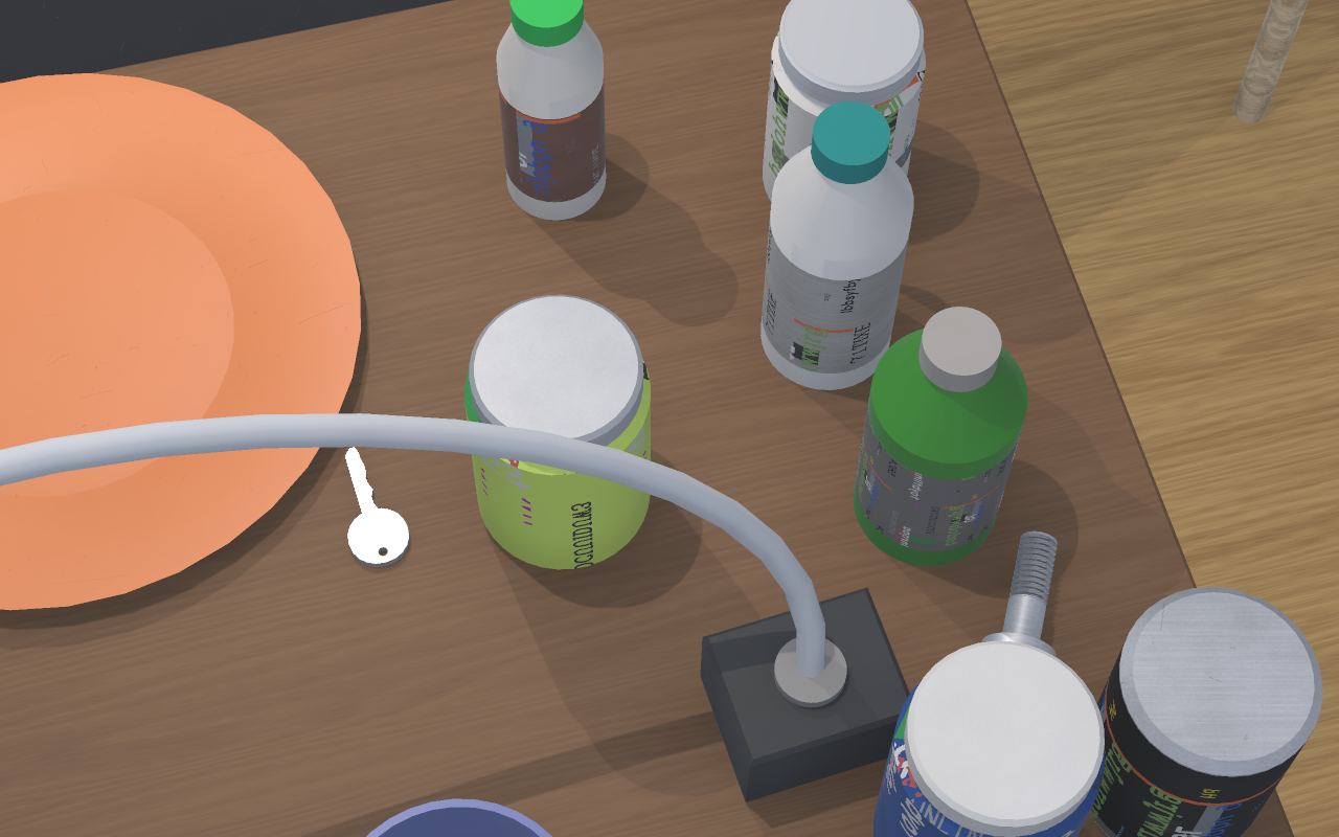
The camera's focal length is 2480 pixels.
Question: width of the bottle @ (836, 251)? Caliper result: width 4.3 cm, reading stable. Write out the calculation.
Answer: Physical size ≈ 4.3 cm, as given
Answer: 4.3 cm
